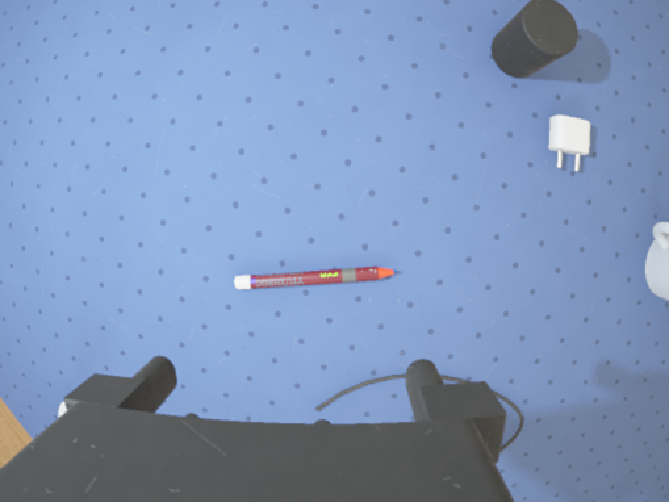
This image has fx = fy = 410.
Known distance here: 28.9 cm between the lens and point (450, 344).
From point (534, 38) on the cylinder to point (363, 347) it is 23.8 cm.
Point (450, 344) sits 28.9 cm from the camera.
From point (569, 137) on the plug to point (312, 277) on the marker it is 20.7 cm.
